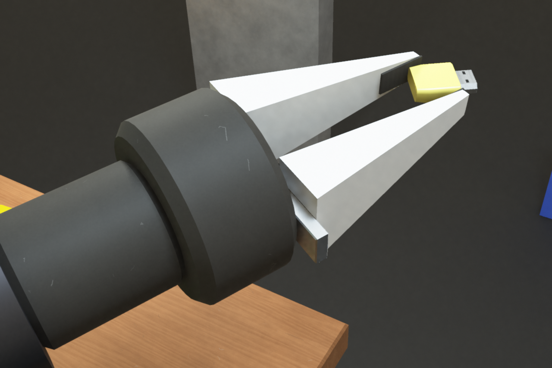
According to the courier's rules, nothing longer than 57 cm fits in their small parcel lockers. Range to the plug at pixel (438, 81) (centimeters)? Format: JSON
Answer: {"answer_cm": 33.1}
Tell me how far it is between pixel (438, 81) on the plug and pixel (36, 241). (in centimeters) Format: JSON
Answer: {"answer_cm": 19.4}
